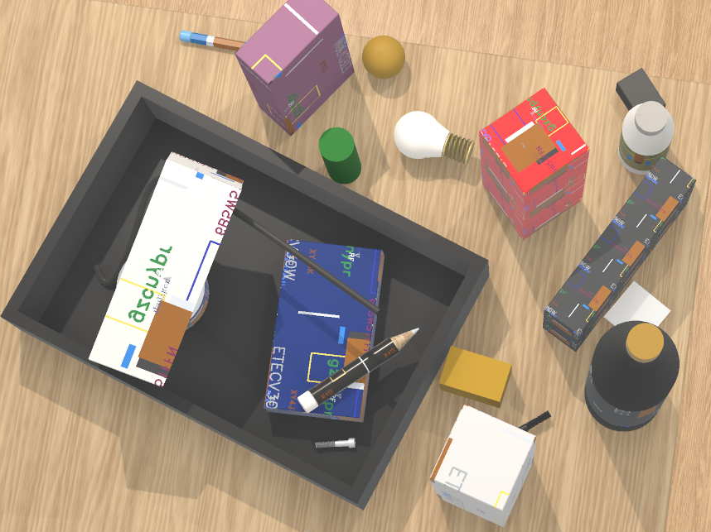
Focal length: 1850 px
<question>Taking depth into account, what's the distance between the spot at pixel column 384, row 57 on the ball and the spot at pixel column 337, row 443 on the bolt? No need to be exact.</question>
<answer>0.4 metres</answer>
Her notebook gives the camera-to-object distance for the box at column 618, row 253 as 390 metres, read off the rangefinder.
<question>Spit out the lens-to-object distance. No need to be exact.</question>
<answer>That 390 metres doesn't fit this picture. I'd estimate 1.7 metres.</answer>
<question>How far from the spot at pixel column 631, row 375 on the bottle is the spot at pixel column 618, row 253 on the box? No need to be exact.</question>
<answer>0.2 metres</answer>
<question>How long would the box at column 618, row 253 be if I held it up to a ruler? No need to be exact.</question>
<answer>0.2 metres</answer>
